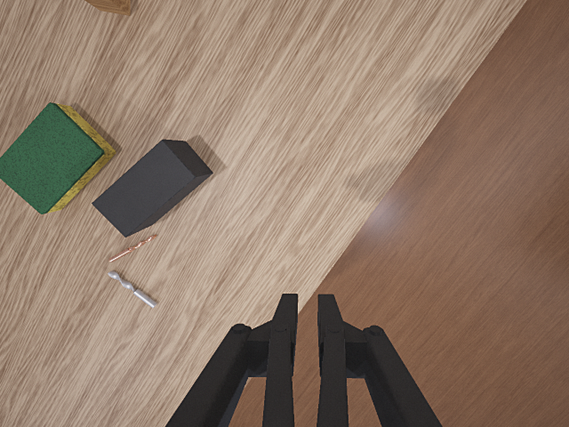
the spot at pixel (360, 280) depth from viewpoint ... 1112 mm
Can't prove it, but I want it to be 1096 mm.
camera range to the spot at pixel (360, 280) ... 1112 mm
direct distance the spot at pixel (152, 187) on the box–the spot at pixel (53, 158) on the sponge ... 119 mm
